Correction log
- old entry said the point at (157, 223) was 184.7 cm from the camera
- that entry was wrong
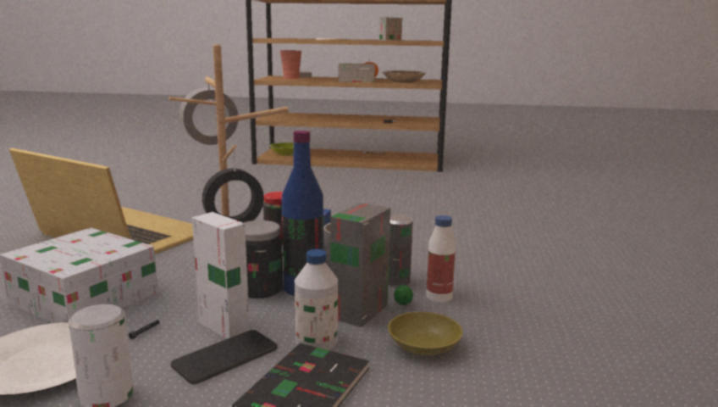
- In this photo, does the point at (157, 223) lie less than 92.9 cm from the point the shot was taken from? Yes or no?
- No.
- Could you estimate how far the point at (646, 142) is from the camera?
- About 271 cm.
